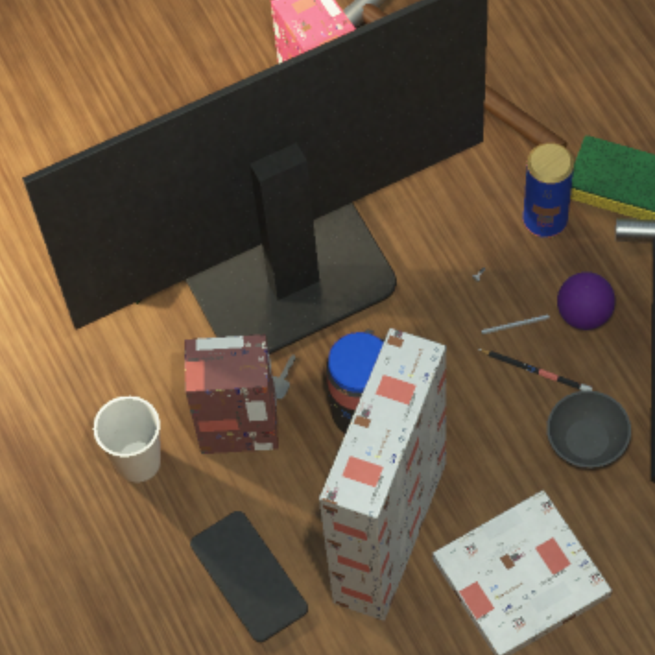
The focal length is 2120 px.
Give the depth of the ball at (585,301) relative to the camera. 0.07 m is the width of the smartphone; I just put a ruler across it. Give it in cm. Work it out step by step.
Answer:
Physical span ≈ 6.5 cm
Edge pixels: (565, 280), (606, 321)
Span in pixels = √((606 - 565)² + (321 - 280)²) = 58 px
Distance = focal length × physical span / span in pixels = 2120 × 6.5 / 58 = 237.6 cm
